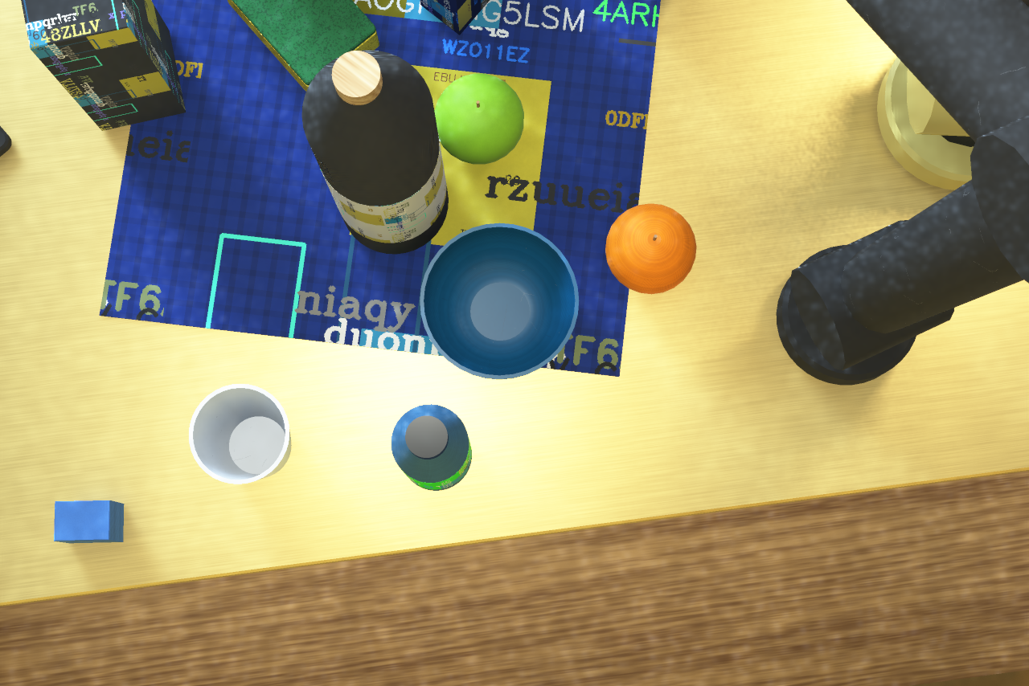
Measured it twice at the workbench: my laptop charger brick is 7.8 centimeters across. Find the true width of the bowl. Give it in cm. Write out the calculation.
Depth ≈ 121.8 cm
Edges: (443, 245), (554, 356)
Size in the image = √((554 − 443)² + (356 − 245)²) = 157 px
Focal length ≈ 1560 px
Physical size = depth × size in the image / focal length = 121.8 × 157 / 1560 = 12.3 cm
